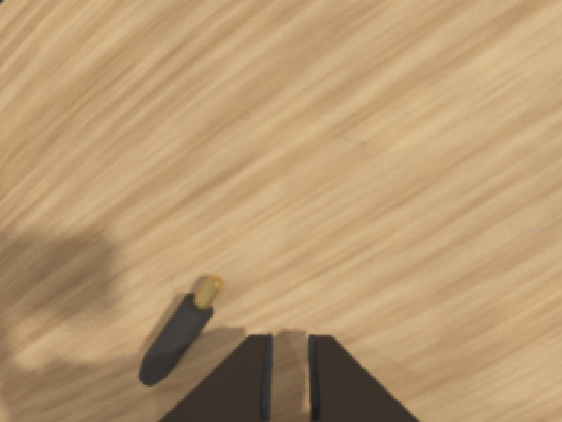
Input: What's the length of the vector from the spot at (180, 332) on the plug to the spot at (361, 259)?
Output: Between the spot at (180, 332) on the plug and the spot at (361, 259), the distance is 2.3 in.
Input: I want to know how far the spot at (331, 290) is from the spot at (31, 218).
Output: Taking depth into account, the spot at (331, 290) and the spot at (31, 218) are 4.5 in apart.
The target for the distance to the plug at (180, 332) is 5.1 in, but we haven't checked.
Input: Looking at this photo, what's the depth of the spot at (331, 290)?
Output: In camera coordinates, the spot at (331, 290) has a depth of 5.4 in.
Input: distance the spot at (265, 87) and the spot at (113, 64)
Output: Taking depth into account, the spot at (265, 87) and the spot at (113, 64) are 2.2 in apart.
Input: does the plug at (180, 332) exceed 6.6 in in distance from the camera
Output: nope
